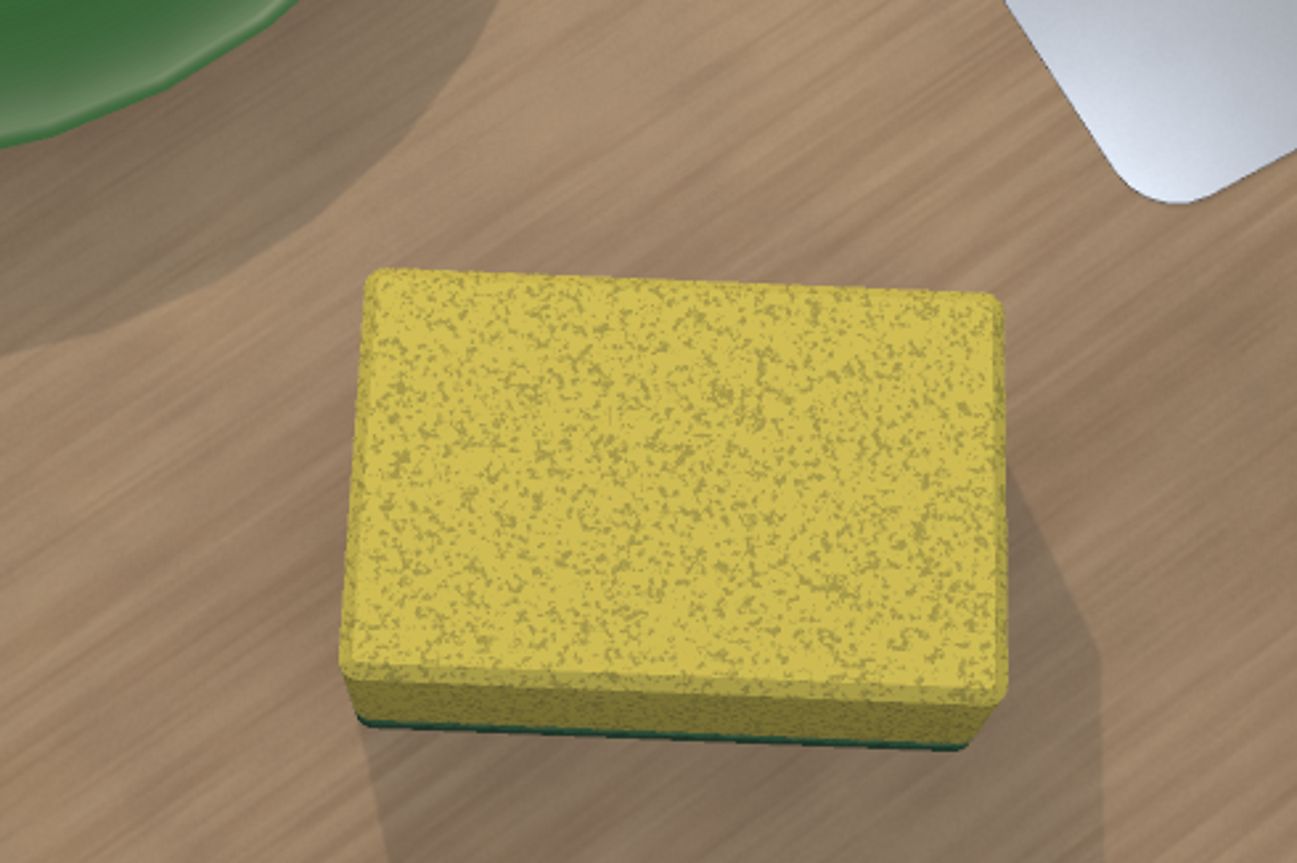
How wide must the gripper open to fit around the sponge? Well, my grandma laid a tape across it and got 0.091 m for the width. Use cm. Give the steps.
Real span = 9.1 cm (given)
No estimate is needed, so the answer is 9.1 cm.
